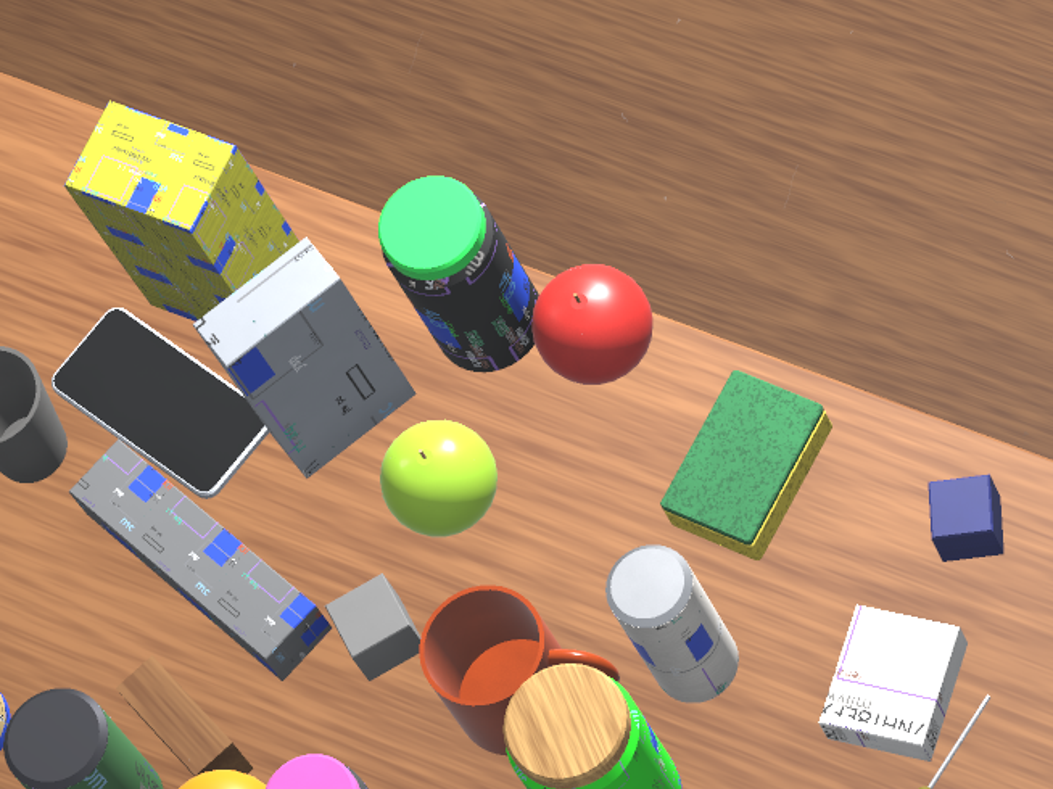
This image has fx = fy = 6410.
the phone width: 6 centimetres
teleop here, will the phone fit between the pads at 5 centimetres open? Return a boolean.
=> False
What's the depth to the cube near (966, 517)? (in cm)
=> 333
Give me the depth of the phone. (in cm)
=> 349
